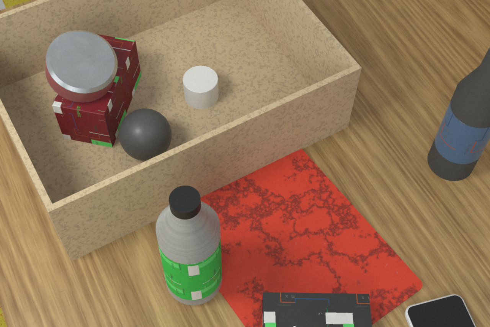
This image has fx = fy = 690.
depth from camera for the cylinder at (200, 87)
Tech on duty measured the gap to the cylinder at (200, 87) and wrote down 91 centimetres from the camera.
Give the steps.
Depth ≈ 91.0 cm (from the question)
So the depth is 91.0 cm.
